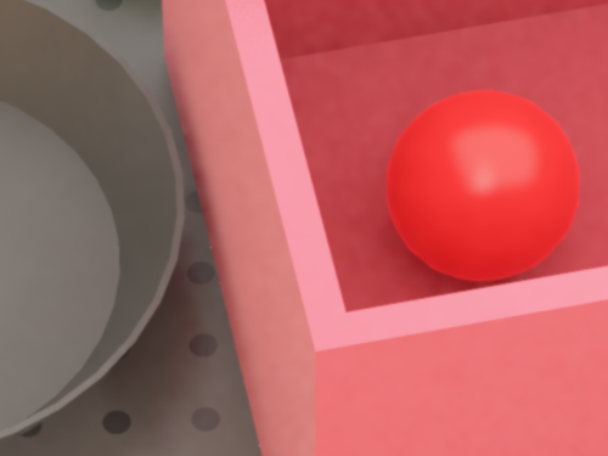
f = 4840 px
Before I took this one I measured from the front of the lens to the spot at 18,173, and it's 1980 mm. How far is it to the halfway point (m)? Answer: That comes to 0.99 m.
